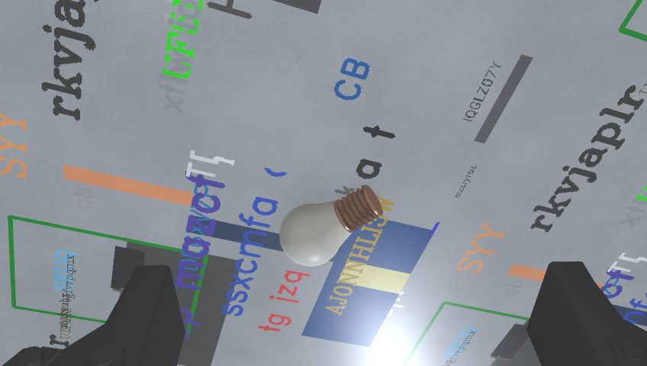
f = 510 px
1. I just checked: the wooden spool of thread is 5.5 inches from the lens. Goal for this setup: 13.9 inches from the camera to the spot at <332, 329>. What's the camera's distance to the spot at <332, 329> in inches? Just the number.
10.1
